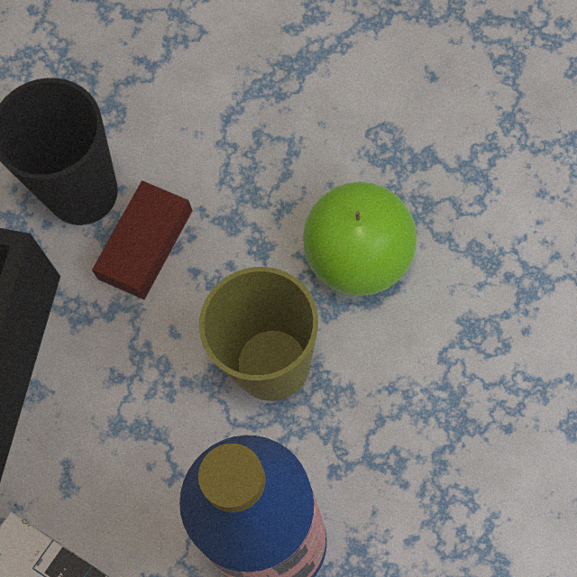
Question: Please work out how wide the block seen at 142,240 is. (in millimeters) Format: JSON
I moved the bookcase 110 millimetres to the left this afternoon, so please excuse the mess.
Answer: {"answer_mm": 38}

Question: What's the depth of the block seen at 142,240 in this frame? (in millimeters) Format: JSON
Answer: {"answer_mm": 861}

